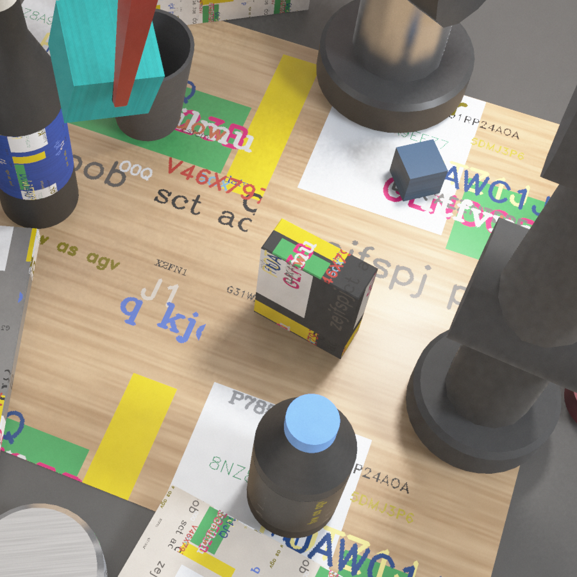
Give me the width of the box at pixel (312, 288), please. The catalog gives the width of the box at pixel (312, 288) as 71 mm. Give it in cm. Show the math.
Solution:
Physical size ≈ 7.1 cm (given)
There's nothing to calculate: the width is 7.1 cm.
